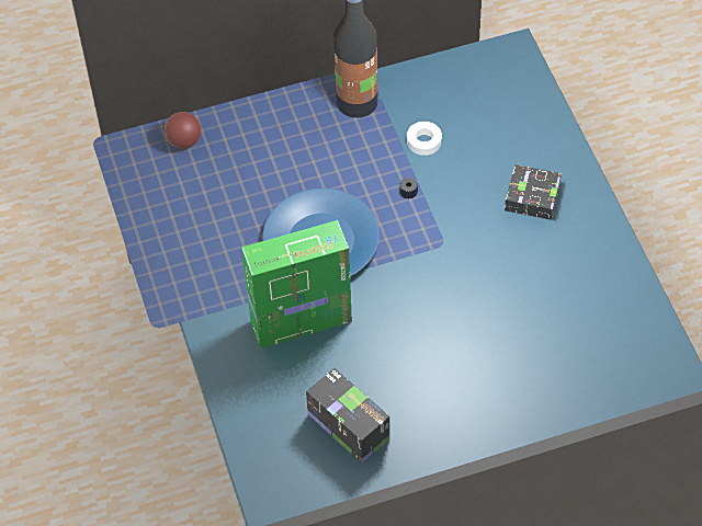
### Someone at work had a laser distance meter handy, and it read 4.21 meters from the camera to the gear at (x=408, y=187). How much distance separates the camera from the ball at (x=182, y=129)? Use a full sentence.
The depth of the ball at (x=182, y=129) is 4.26 meters.

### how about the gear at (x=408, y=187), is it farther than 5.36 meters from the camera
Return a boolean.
false

